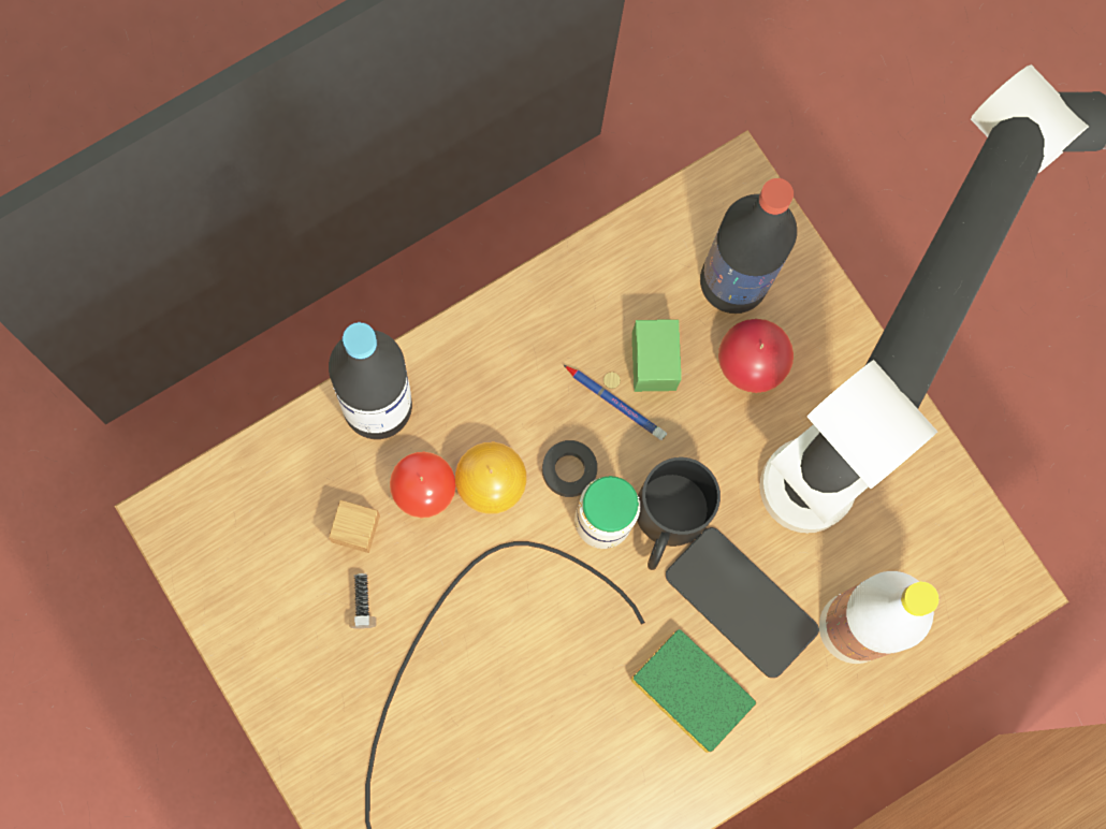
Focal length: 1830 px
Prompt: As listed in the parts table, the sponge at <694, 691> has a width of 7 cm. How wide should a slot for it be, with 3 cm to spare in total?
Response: 10 cm.

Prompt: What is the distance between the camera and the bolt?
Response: 187 cm.

